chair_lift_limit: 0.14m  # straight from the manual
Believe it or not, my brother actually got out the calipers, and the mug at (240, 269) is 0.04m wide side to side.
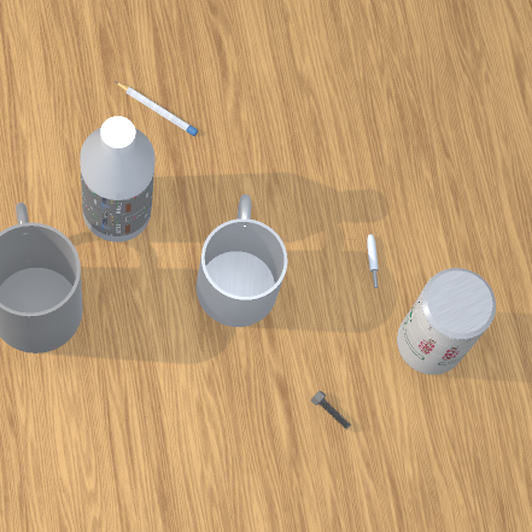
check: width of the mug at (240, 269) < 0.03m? No
